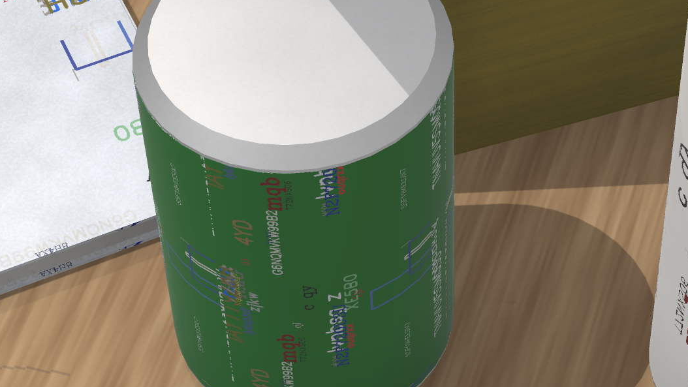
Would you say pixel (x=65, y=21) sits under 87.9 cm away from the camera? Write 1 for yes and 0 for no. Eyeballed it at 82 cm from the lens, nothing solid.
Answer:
1
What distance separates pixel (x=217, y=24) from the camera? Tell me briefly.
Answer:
It's 51.6 cm away.
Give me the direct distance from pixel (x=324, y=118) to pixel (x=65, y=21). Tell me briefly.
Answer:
It's about 18.2 cm.
